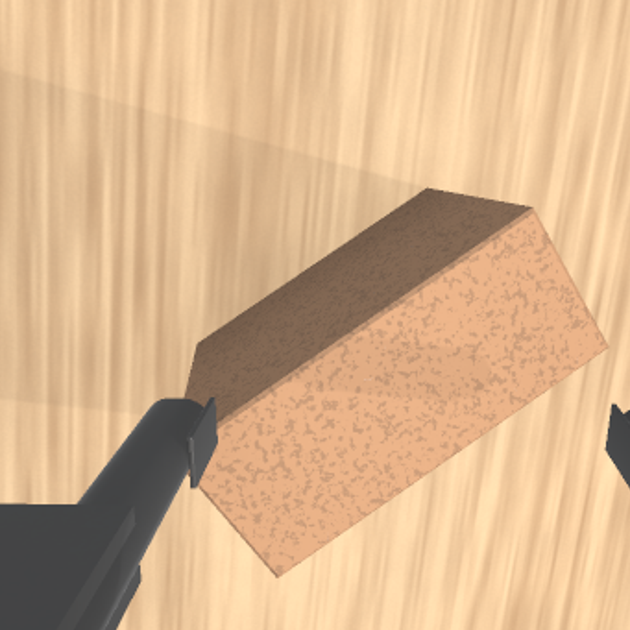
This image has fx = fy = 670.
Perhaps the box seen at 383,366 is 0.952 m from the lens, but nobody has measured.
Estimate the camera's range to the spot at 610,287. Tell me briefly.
Close to 0.209 m.

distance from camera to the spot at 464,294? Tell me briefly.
About 0.123 m from the camera.

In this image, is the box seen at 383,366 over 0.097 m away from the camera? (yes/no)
Yes

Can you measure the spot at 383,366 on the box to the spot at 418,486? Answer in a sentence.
The distance is about 0.106 m.

